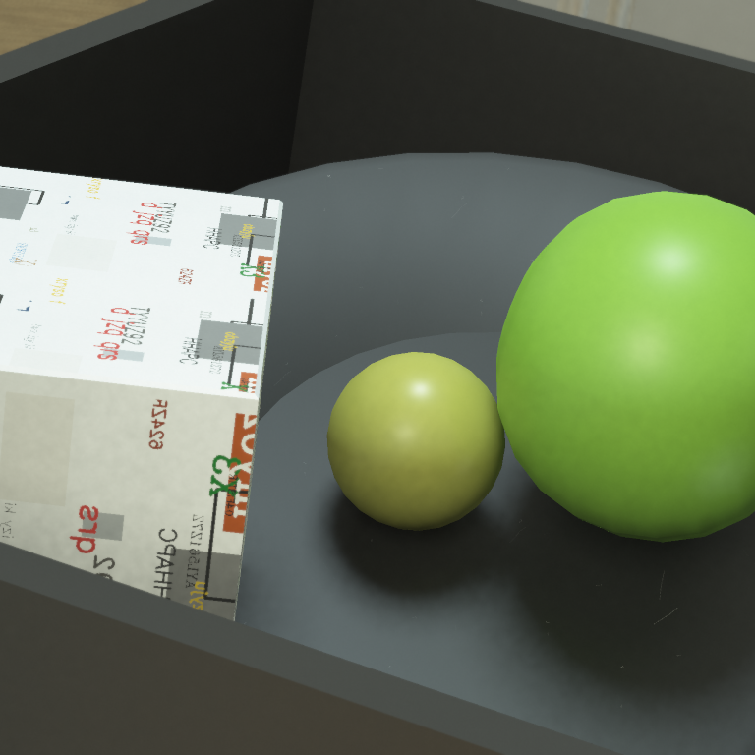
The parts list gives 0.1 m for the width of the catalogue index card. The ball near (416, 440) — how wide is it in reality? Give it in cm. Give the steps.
Distance from the camera ≈ 64.1 cm
Endpoints: (352, 378), (478, 504)
Span in pixels = √((478 - 352)² + (504 - 378)²) = 178 px
Focal length ≈ 2900 px
Real span = distance from the camera × span in pixels / focal length = 64.1 × 178 / 2900 = 3.9 cm
